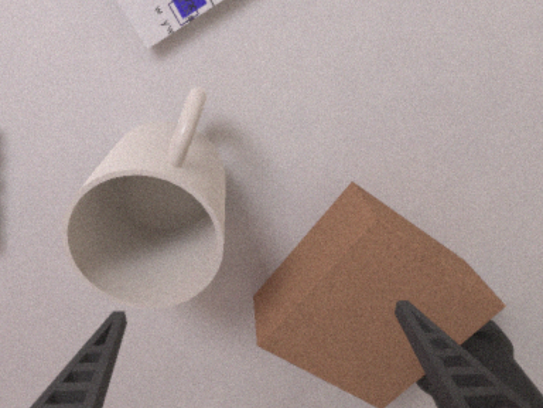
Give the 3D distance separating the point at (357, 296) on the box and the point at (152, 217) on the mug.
16.1 centimetres
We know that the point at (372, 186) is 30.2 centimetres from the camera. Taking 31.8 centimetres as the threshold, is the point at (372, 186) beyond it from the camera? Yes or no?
No
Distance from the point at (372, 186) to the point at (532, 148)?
10.8 centimetres
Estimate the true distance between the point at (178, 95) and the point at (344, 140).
11.1 centimetres
